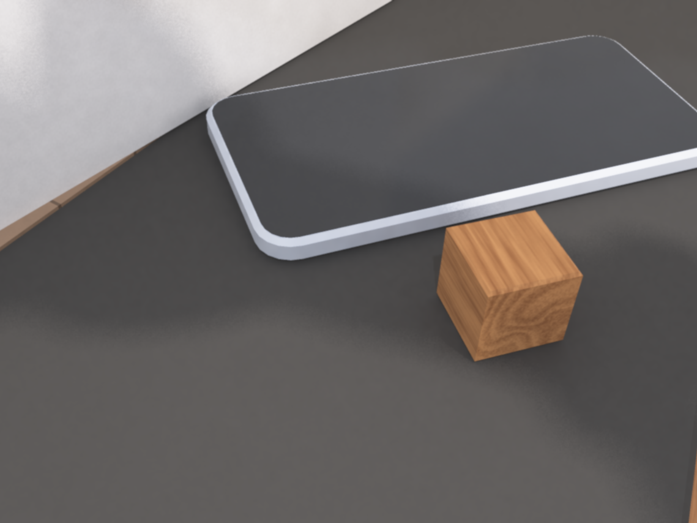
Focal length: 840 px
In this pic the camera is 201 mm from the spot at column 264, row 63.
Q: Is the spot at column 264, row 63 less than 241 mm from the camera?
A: yes
